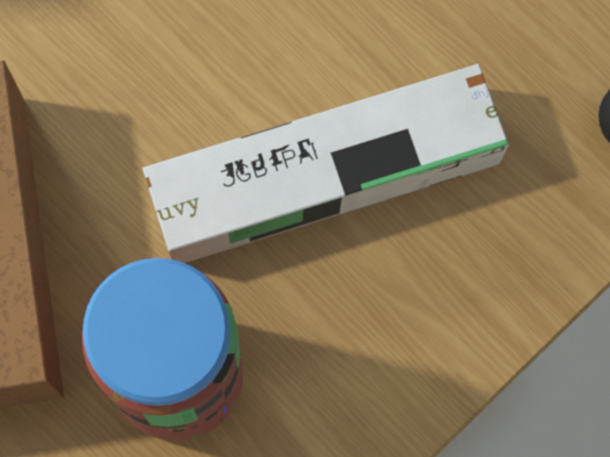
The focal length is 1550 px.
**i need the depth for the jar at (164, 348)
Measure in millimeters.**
653 mm

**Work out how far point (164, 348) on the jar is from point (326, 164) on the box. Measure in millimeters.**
166 mm

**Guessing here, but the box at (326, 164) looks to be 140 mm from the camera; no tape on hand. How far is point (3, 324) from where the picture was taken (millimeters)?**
734 mm

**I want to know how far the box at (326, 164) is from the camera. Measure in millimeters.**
779 mm

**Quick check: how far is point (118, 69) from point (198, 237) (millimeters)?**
117 mm

